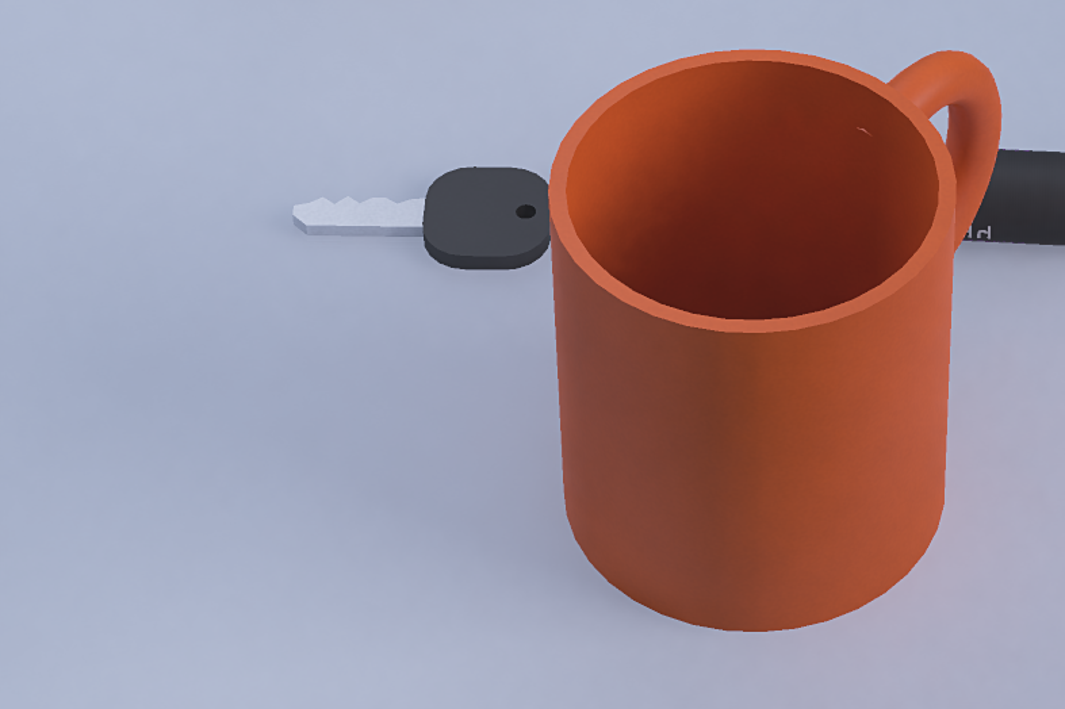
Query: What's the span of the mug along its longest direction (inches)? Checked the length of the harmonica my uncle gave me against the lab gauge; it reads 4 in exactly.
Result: 4.1 in.
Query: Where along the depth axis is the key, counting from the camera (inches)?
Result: 33 in.
